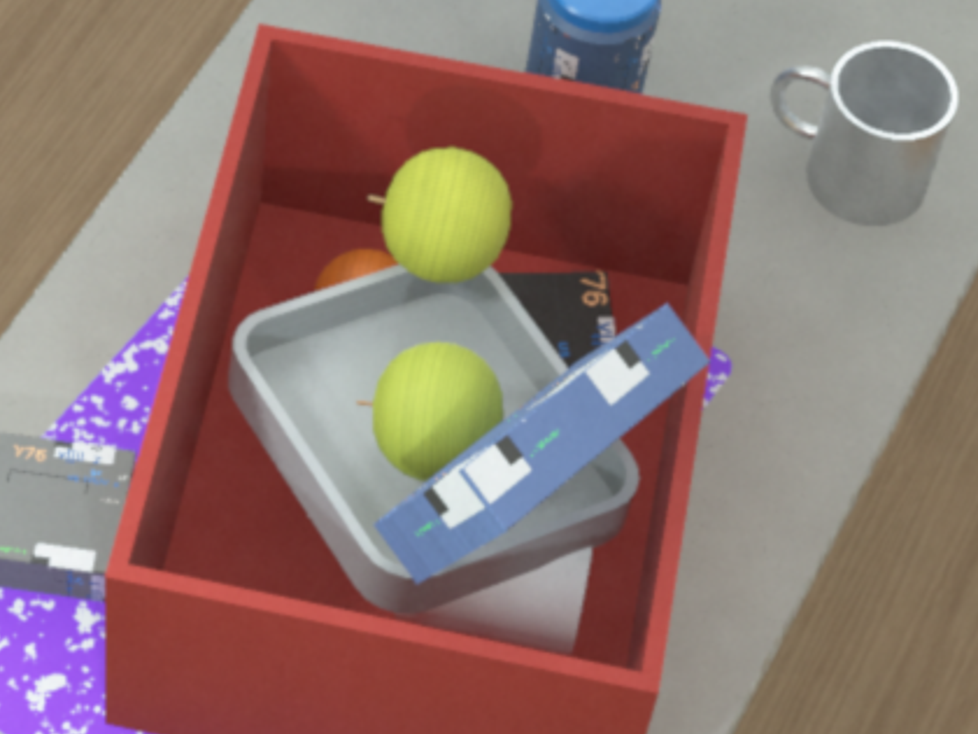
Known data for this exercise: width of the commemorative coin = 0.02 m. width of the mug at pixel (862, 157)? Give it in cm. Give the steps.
Depth ≈ 205.2 cm
Opposite edges: (812, 153), (953, 113)
Span in the image = √((953 - 812)² + (153 - 113)²) = 147 px
Focal length ≈ 3190 px
Actual span = depth · span in the image / focal length = 205.2 · 147 / 3190 = 9.5 cm
